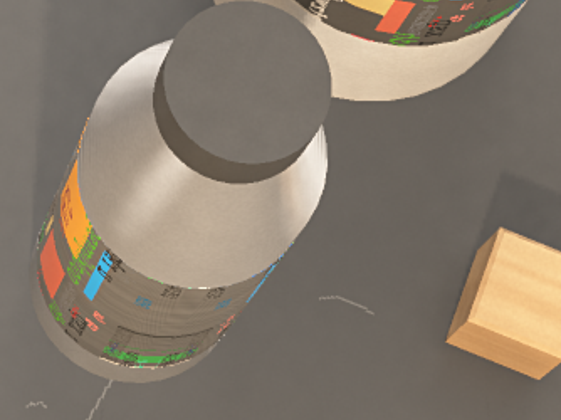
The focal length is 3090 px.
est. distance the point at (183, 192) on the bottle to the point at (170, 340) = 7.9cm
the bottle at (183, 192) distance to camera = 55.9cm
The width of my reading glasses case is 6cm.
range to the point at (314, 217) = 68.9cm
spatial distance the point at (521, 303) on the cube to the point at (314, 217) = 5.2cm
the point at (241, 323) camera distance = 68cm
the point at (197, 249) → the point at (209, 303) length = 3.4cm
